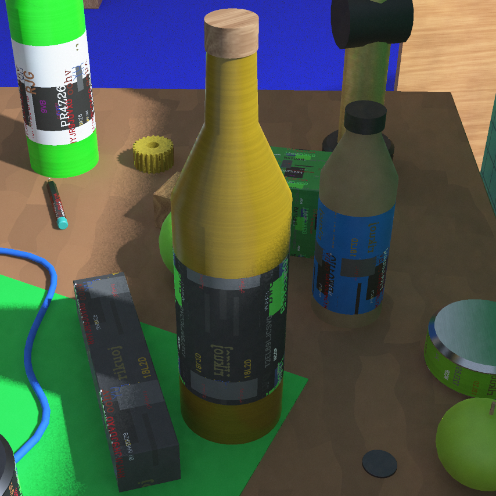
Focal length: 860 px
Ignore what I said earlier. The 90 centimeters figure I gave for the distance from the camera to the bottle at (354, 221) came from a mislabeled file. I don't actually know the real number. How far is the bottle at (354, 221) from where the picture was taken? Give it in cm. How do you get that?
Real size ~ 5.7 cm
Edges: (318, 211), (393, 217)
Size in pixels = sqrt((393 - 318)**2 + (217 - 211)**2) = 75 px
Depth = focal length * real size / size in pixels = 860 * 5.7 / 75 = 65.4 cm
